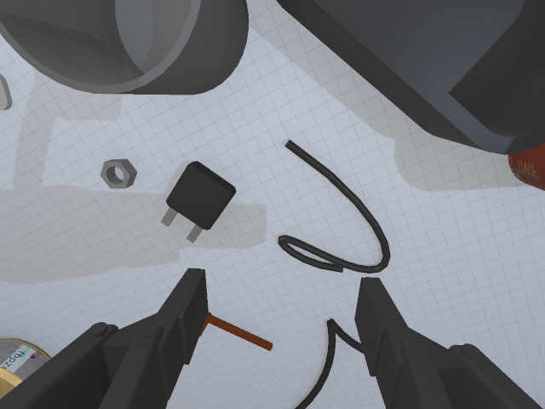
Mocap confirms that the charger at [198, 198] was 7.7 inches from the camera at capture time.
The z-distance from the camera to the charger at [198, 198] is 7.7 inches.
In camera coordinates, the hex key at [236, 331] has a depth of 9.8 inches.
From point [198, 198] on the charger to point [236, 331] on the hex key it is 5 inches.
